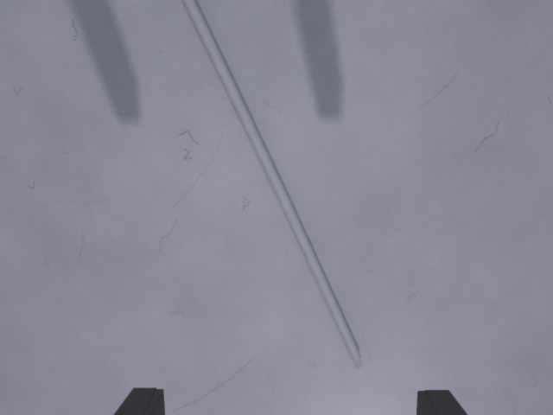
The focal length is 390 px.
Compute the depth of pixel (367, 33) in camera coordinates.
Approximately 0.148 metres.
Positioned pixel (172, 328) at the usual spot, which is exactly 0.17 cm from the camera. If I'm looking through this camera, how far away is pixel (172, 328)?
Roughly 0.174 metres. The 0.17 cm figure must have the wrong number or unit.
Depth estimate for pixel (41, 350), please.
Approximately 0.178 metres.
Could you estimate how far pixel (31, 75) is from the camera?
Approximately 0.154 metres.
